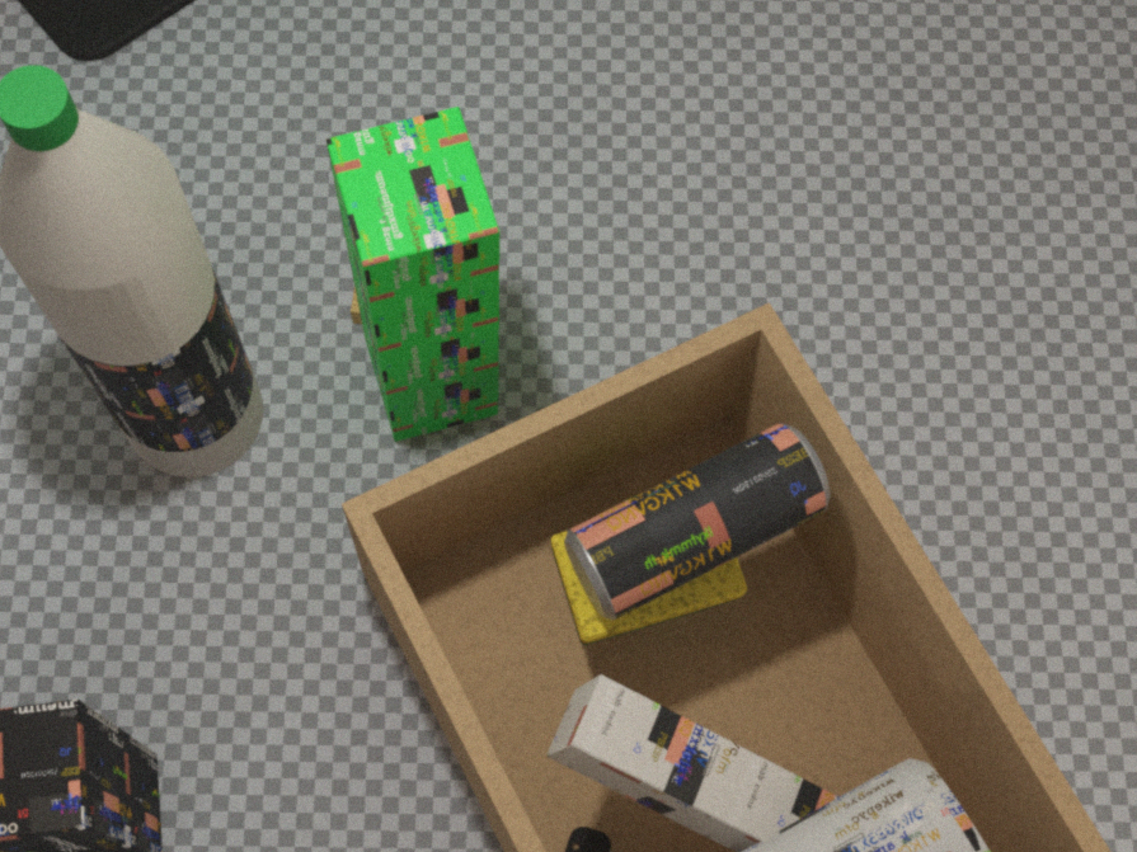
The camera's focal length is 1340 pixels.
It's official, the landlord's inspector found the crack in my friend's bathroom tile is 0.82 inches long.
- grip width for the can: 2 inches
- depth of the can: 26.9 inches
